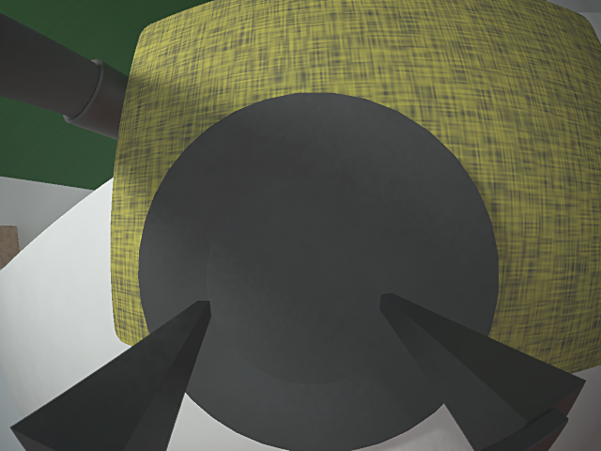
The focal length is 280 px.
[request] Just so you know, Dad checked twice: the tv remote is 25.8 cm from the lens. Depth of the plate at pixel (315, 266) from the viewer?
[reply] In camera coordinates, the plate at pixel (315, 266) has a depth of 19.4 cm.
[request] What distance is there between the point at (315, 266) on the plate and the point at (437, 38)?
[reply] The direct distance between the point at (315, 266) on the plate and the point at (437, 38) works out to 21.3 cm.
